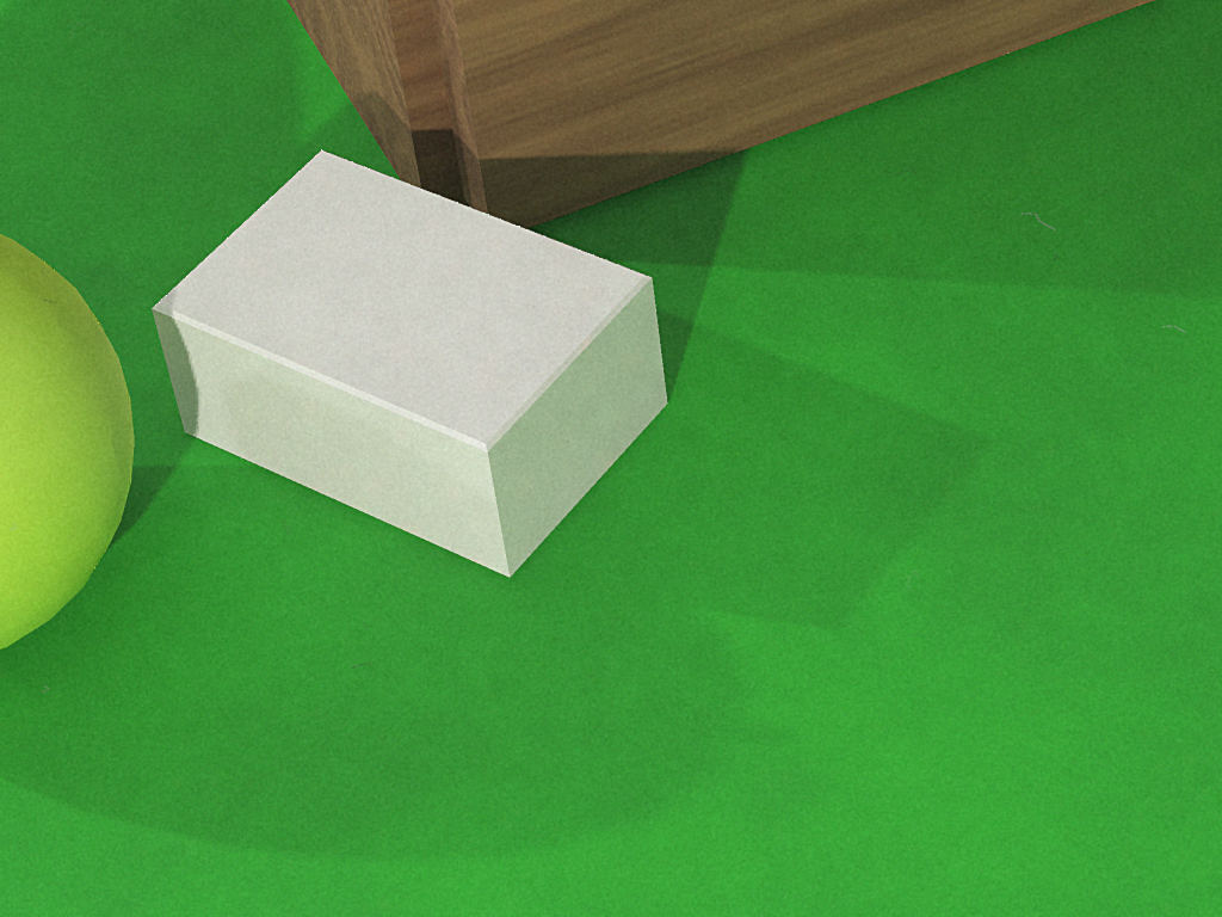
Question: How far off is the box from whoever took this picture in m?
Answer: Approx. 0.544 m

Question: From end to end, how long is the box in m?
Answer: Approx. 0.079 m

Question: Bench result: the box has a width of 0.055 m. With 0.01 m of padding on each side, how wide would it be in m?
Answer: 0.075 m

